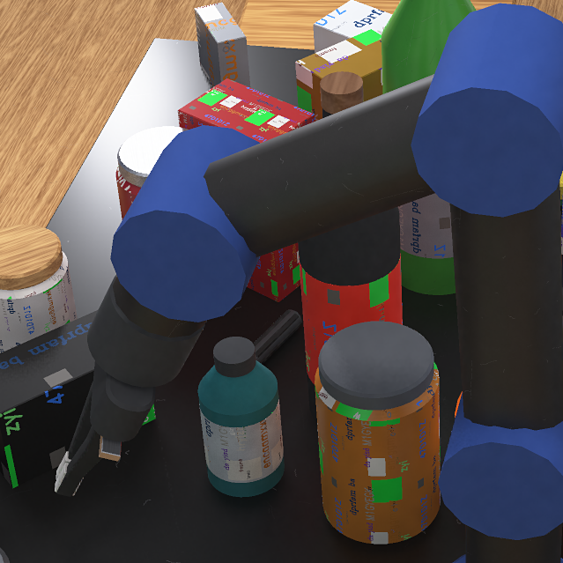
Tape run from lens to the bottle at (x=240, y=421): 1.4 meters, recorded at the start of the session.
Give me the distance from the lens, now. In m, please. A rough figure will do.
1.4
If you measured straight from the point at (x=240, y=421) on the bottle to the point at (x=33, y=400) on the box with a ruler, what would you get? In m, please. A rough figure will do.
0.2
